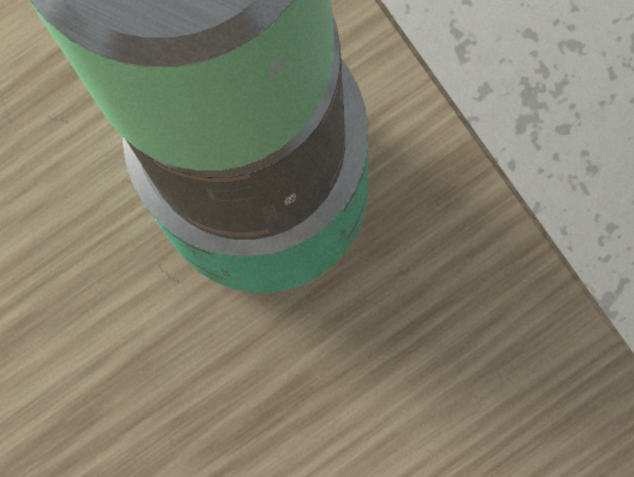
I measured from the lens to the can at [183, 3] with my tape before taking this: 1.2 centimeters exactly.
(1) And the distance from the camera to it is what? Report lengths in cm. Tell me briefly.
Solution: That 1.2 centimeters doesn't fit this picture. I'd estimate 41.4 centimeters.
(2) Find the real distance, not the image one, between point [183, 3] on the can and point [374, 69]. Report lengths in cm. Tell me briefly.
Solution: Around 39.6 centimeters.
